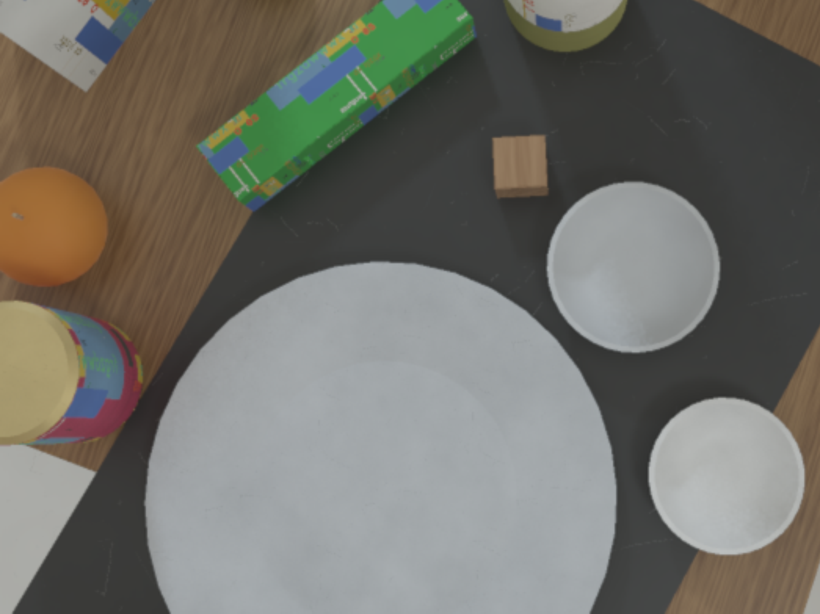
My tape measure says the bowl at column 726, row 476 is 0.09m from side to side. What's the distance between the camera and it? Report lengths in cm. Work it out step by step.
Physical span = 9.0 cm (your figure)
Edges: (649, 476), (803, 476)
Span in pixels = 803 - 649 = 154 px
Focal length: about 1280 px
Depth = focal length * physical span / span in pixels = 1280 * 9.0 / 154 = 74.8 cm
